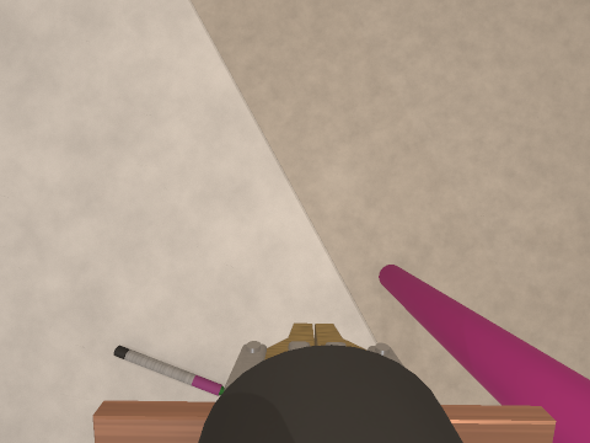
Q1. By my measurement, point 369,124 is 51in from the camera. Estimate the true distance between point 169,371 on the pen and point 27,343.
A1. About 6in.

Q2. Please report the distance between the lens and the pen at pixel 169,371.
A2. About 13.4in.

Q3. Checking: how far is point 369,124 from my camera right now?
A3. 51in.

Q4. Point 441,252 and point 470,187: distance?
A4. About 10.4in.

